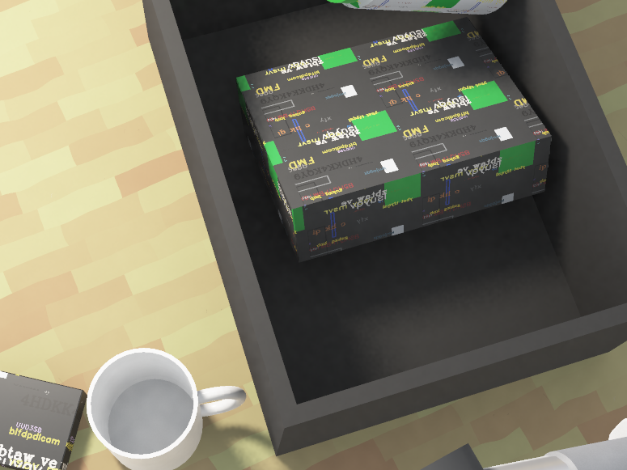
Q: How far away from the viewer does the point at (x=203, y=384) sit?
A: 91cm.
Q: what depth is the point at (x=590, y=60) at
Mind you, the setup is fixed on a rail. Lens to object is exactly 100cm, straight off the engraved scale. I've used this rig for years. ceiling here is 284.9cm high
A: 100cm.
